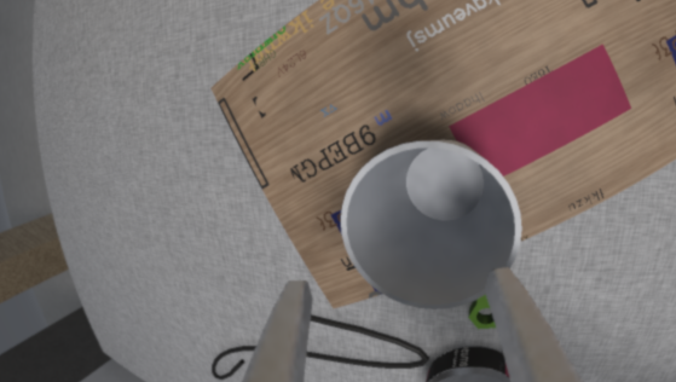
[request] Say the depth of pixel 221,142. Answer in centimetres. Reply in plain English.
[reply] It's about 30.6 cm away.
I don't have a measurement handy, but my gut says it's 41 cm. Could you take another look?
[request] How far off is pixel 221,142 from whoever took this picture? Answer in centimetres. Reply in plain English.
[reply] About 30.6 cm.
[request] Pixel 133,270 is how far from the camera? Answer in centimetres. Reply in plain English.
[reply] About 44.2 cm from the camera.
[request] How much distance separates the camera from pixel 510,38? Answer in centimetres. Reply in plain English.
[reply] Depth: 19.3 cm.
